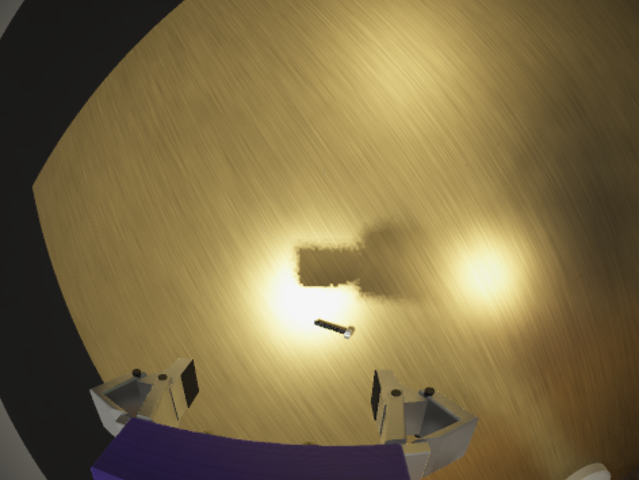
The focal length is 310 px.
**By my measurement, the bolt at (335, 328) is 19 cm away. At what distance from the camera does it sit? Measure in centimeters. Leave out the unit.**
19

